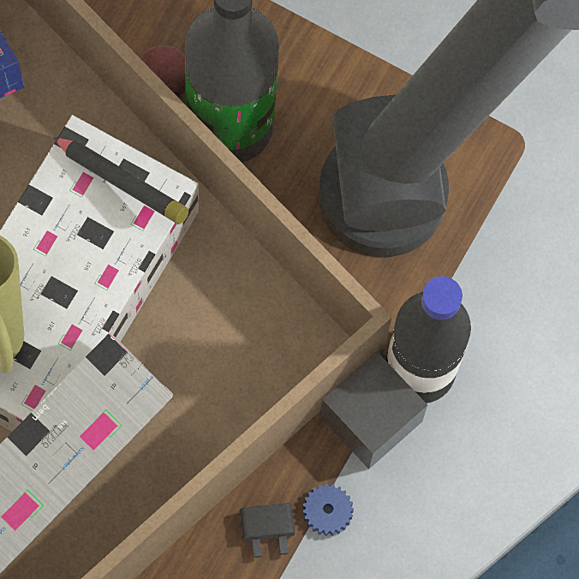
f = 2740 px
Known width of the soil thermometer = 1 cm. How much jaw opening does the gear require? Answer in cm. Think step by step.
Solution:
Depth ≈ 226.4 cm
Edges: (304, 510), (353, 510)
Size in pixels = 353 - 304 = 49 px
Actual size = depth · size in pixels / focal length = 226.4 · 49 / 2740 = 4.0 cm
